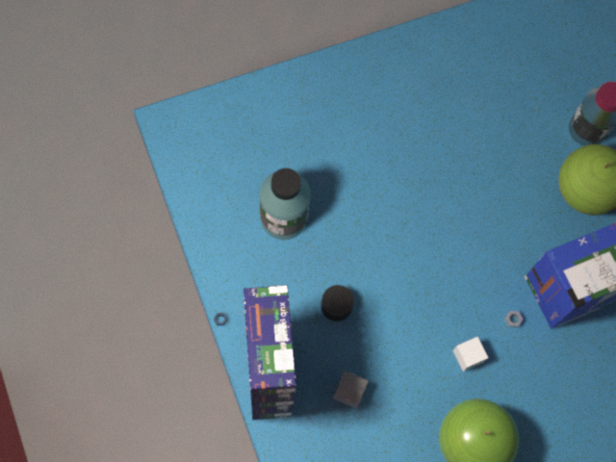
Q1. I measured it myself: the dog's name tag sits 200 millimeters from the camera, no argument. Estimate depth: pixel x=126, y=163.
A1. 2104 millimeters

